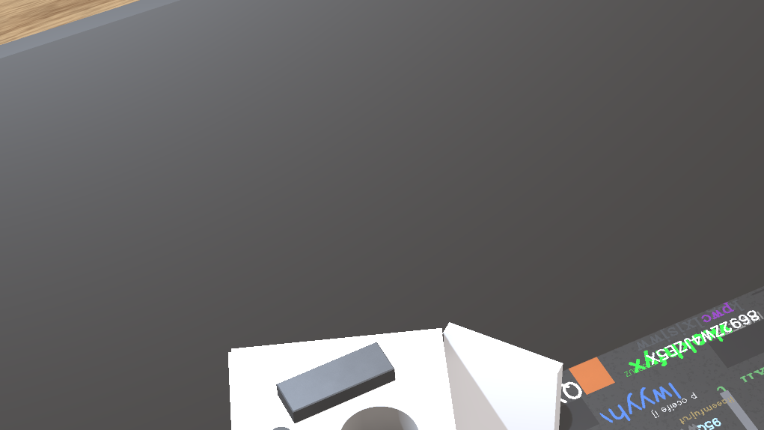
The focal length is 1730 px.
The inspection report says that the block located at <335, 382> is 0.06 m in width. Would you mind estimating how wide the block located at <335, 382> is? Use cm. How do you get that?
Actual size ≈ 6.0 cm (from the question)
So the width is 6.0 cm.
